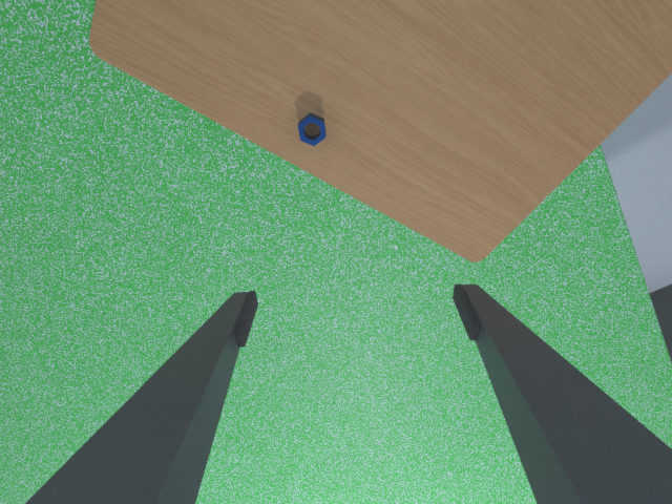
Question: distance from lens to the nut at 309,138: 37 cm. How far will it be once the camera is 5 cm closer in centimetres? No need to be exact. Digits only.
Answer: 32

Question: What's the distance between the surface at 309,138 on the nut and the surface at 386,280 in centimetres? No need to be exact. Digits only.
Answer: 22

